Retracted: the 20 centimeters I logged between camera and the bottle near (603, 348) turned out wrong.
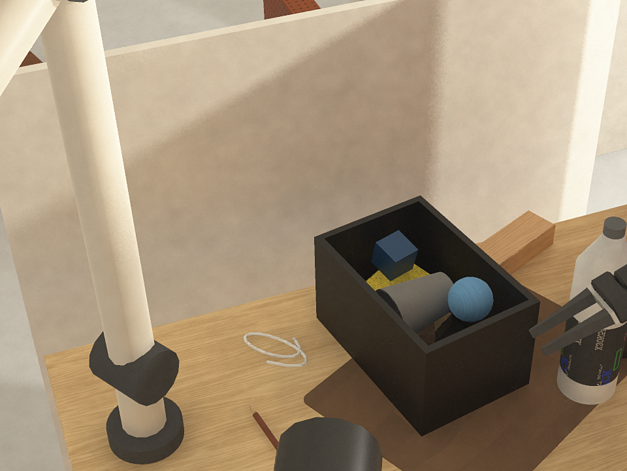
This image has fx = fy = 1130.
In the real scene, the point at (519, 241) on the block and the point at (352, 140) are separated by 34 centimeters, point to point.
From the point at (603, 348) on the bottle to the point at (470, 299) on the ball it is 20 centimeters.
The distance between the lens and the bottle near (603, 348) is 162 centimeters.
